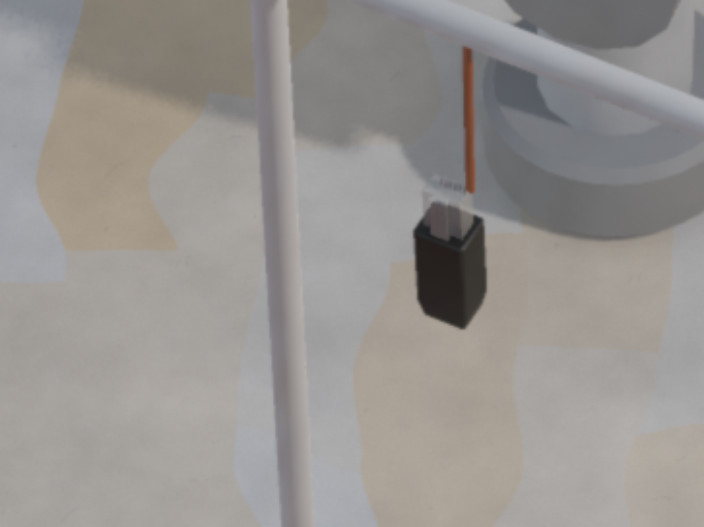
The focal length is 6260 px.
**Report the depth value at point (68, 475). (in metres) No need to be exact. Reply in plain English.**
Point (68, 475) sits about 2.1 m away.

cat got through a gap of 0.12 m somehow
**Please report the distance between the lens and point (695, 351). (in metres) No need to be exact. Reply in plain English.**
Point (695, 351) sits about 2.2 m away.

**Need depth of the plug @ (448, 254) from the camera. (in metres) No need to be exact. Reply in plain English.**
It's roughly 1.7 m from the lens.

